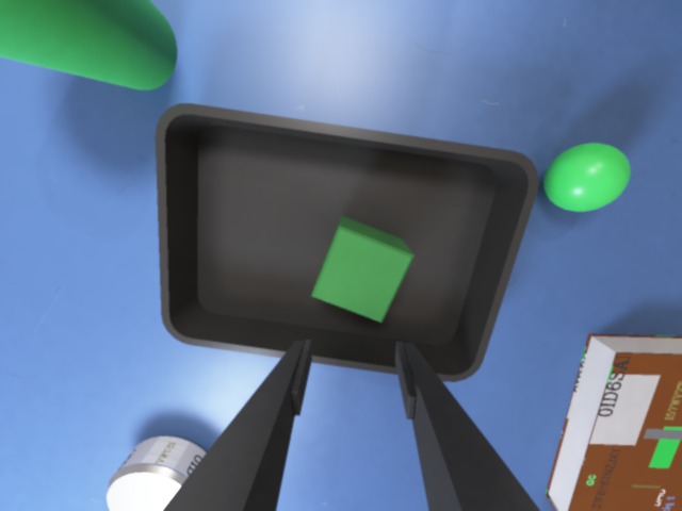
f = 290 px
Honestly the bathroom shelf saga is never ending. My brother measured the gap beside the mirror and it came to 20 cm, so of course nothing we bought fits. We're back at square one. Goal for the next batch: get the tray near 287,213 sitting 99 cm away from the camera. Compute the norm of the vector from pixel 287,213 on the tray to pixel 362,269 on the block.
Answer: About 7.4 cm, straight-line.
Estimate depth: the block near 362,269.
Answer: Roughly 16.5 cm.
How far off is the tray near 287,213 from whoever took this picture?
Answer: Estimated at 20.4 cm.
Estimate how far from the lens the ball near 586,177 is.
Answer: 15.9 cm, roughly.
